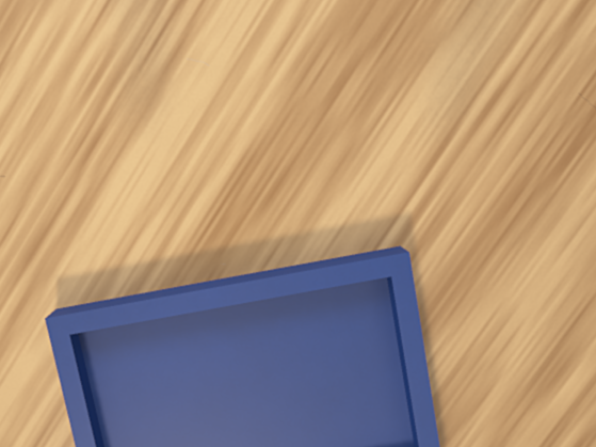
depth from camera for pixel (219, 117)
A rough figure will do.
18 cm

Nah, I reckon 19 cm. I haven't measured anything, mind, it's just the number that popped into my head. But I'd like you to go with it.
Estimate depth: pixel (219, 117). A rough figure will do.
18 cm

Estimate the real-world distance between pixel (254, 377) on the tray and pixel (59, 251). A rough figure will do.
7 cm

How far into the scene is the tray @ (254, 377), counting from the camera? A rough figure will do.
19 cm

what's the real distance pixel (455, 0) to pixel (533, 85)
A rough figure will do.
3 cm

